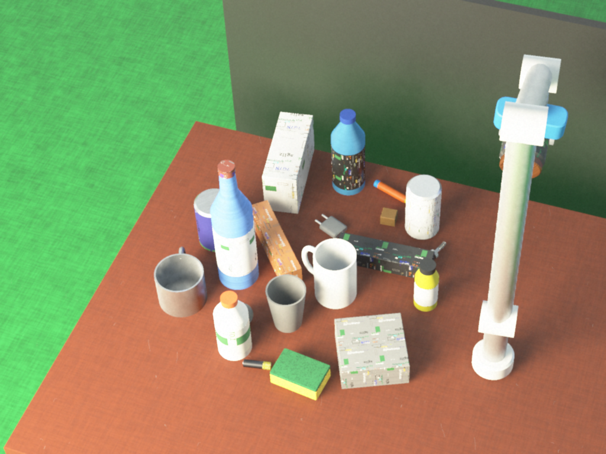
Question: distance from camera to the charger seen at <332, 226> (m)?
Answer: 2.5m, roughly.

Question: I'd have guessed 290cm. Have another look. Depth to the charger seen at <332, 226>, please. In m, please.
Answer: I'd estimate 2.5m.

